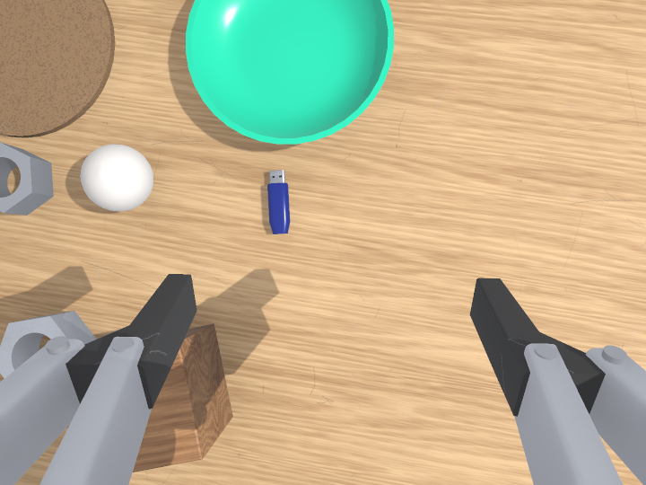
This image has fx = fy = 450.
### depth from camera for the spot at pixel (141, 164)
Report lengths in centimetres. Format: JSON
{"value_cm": 22}

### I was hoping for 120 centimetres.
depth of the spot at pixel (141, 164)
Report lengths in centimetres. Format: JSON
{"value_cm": 22}

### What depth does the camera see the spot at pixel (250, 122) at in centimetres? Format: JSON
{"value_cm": 23}

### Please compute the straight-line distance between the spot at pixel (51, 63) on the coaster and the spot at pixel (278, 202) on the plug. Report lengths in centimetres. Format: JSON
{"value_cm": 15}

